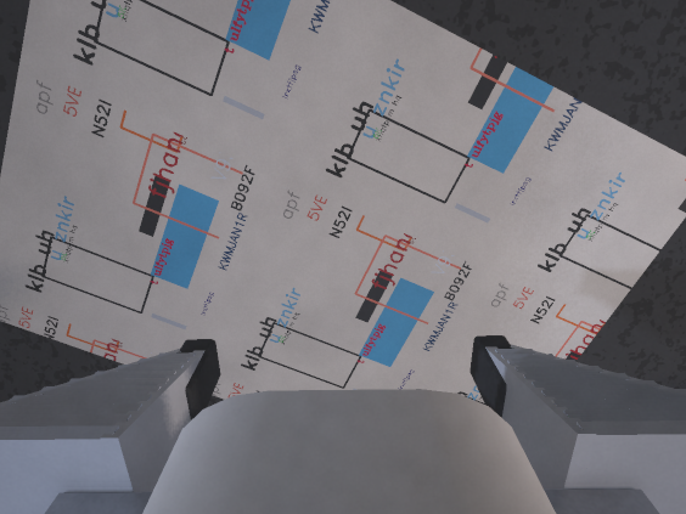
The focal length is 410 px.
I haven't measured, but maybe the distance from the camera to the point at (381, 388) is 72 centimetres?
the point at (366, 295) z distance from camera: 20.5 centimetres
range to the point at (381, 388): 22.5 centimetres
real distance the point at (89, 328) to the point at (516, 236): 22 centimetres
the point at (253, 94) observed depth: 17.2 centimetres
